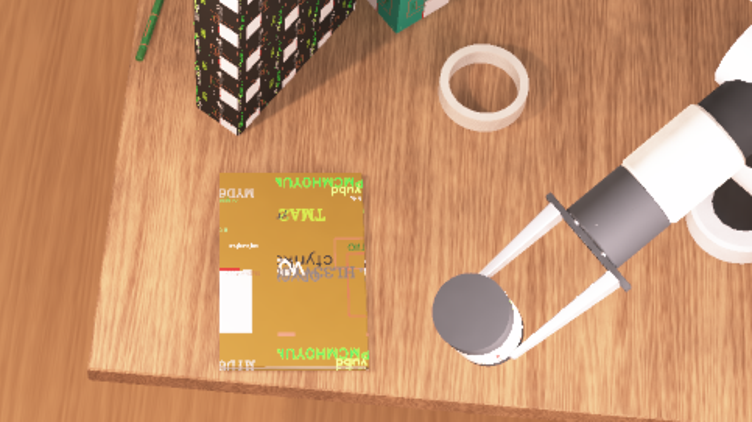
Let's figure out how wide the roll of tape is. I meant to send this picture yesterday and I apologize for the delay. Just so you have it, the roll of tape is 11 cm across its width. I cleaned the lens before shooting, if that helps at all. 11 cm.
